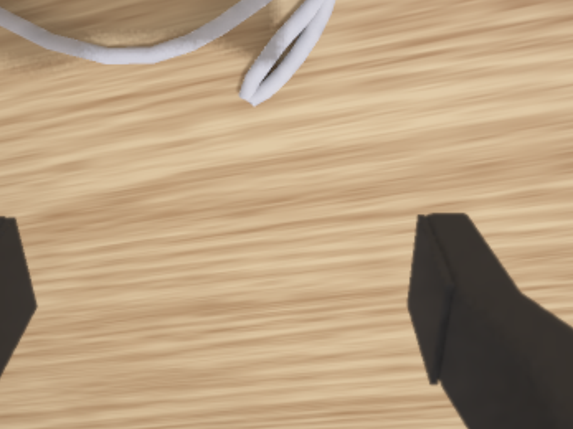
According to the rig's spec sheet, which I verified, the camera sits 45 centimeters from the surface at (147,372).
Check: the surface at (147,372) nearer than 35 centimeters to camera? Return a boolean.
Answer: False
